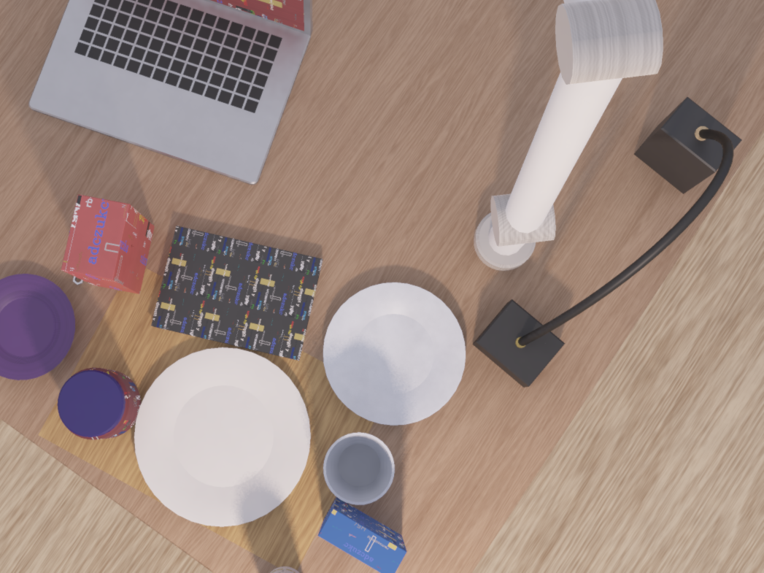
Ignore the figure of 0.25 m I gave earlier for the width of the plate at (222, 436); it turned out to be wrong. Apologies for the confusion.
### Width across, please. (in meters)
around 0.23 m

